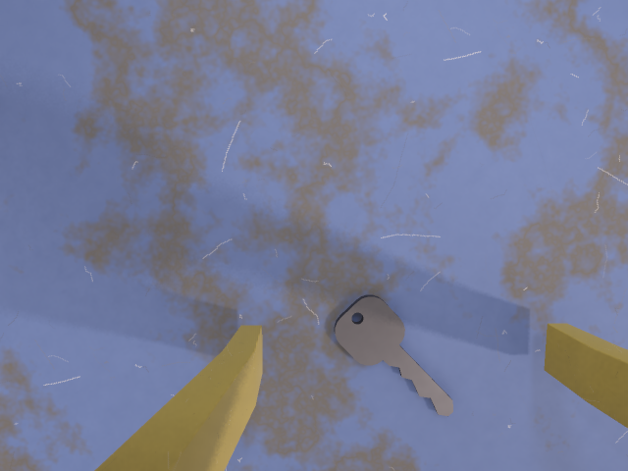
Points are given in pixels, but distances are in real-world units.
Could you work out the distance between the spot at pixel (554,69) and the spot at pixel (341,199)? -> 82mm
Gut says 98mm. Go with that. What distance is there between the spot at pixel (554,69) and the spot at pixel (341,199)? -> 82mm
